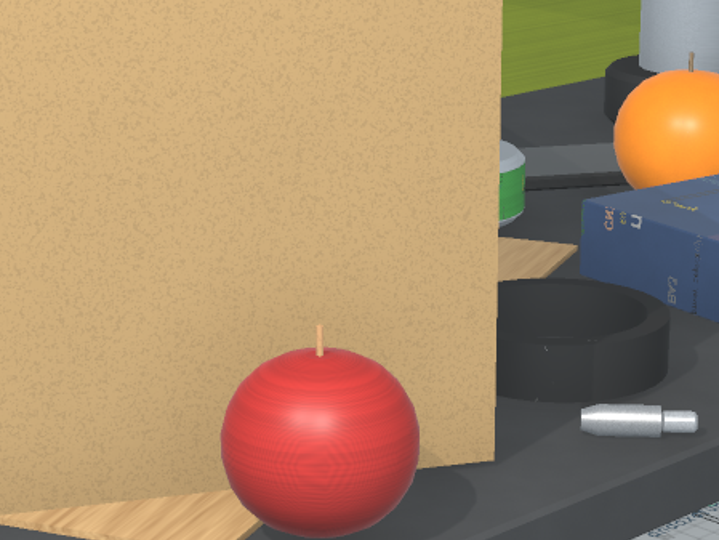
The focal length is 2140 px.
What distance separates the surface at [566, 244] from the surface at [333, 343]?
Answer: 33.8 centimetres
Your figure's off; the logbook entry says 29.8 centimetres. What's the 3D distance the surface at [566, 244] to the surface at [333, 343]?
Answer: 29.8 centimetres
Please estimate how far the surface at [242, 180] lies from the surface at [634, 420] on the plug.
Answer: 16.6 centimetres
